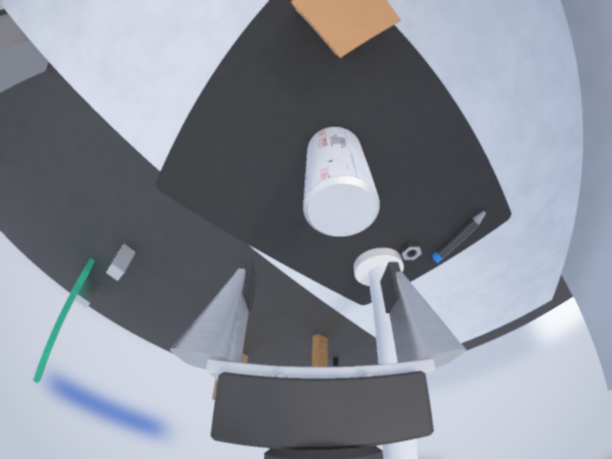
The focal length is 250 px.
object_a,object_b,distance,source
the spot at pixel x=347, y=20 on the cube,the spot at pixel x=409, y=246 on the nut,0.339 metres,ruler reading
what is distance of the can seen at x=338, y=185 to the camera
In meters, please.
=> 0.194 metres.
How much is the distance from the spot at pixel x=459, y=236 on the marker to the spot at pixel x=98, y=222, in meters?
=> 2.282 metres.
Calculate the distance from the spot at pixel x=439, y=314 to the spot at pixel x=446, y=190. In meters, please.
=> 0.421 metres.
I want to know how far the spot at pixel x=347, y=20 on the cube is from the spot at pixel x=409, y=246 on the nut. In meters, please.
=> 0.339 metres.
